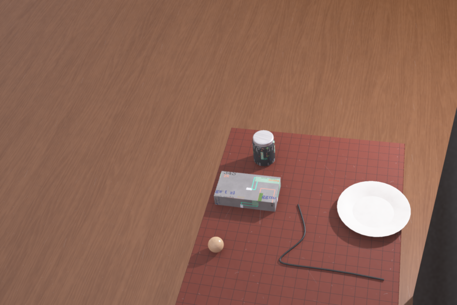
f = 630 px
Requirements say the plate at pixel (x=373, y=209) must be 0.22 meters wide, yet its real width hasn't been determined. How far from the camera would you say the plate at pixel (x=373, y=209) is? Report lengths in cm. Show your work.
True size ≈ 20.0 cm
Endpoints: (337, 204), (410, 213)
Size in the image = √((410 - 337)² + (213 - 204)²) = 74 px
Depth = focal length × true size / size in the image = 630 × 20.0 / 74 = 170.3 cm
